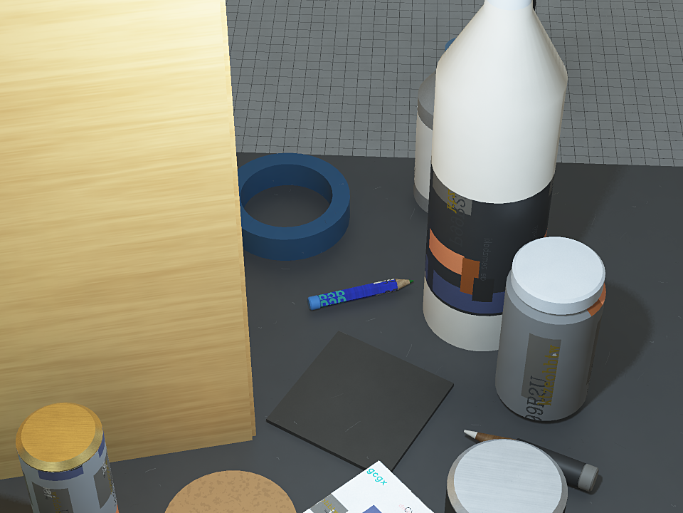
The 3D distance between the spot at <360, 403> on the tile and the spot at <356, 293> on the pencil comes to 4 in.
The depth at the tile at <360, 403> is 42 in.
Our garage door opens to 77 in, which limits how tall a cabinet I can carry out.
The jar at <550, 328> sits 39 in from the camera.
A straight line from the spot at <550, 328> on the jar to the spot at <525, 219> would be 3 in long.
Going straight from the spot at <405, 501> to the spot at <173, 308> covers 9 in.
